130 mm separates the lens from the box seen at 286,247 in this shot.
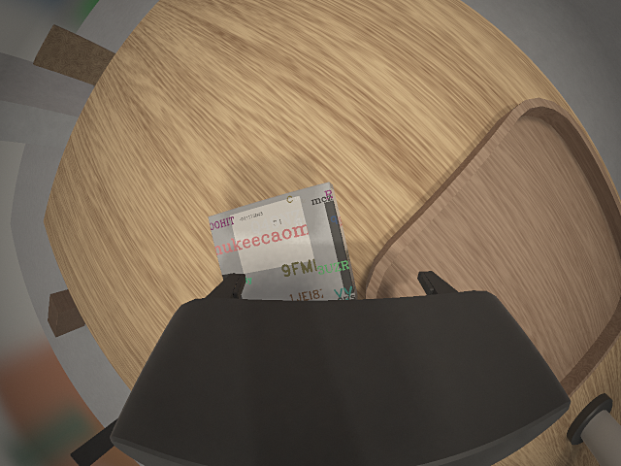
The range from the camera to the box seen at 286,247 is 130 mm.
